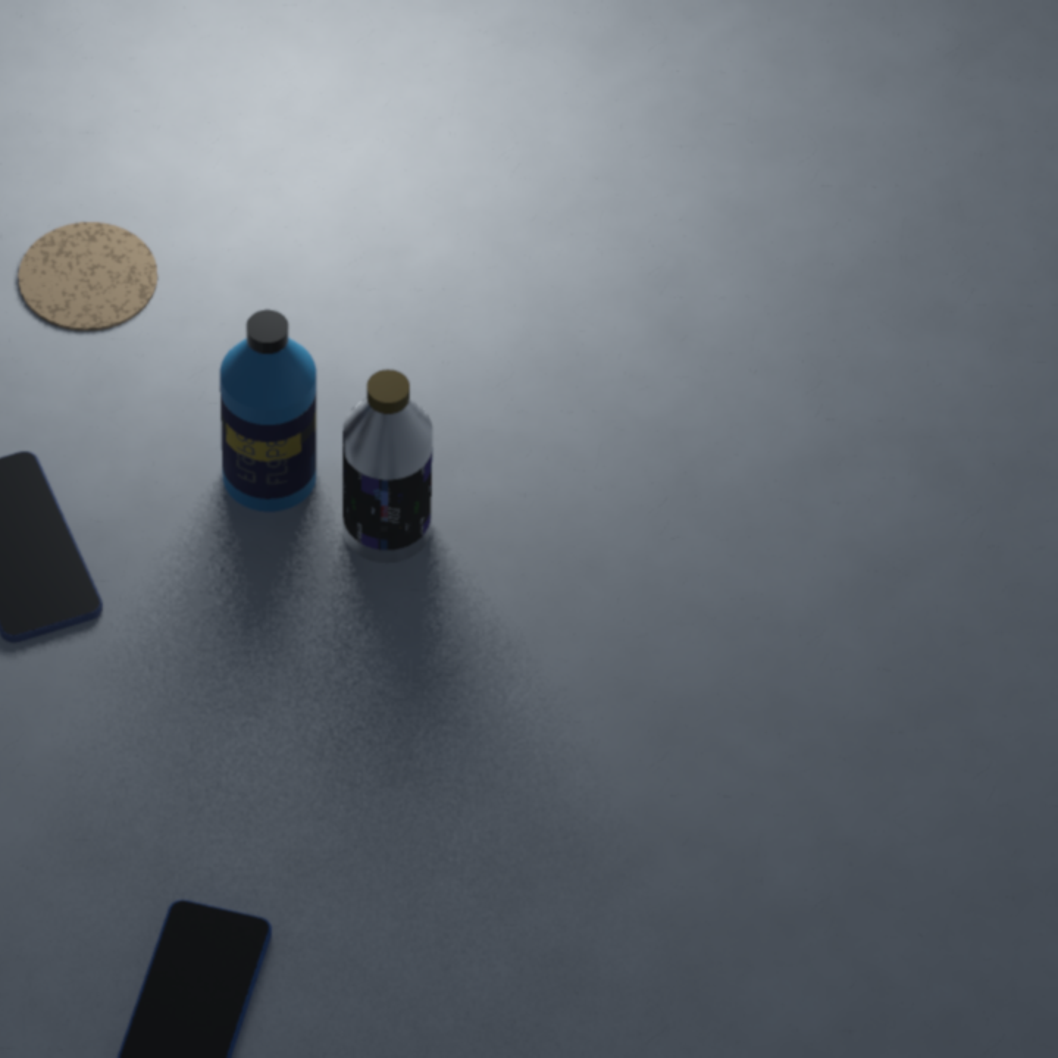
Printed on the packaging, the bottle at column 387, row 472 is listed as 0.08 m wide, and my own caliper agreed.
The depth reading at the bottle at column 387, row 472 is 5.21 m.
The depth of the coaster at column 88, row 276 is 5.53 m.
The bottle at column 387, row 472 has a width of 0.08 m.
